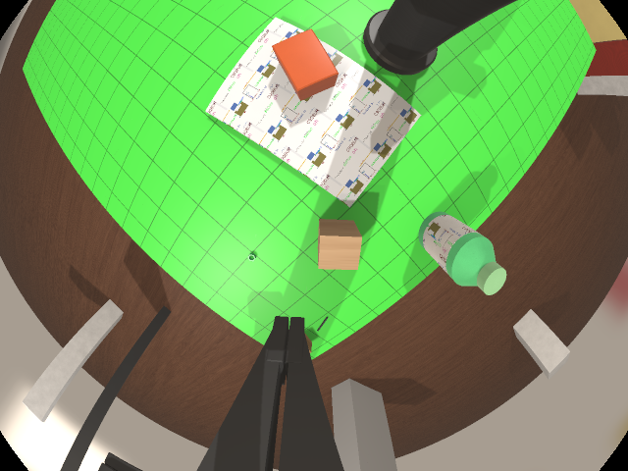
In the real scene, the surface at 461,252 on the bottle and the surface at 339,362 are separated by 143.3 cm, point to point.
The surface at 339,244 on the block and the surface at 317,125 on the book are 13 cm apart.
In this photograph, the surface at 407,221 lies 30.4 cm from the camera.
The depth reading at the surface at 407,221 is 30.4 cm.
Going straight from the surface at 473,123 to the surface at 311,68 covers 24.2 cm.
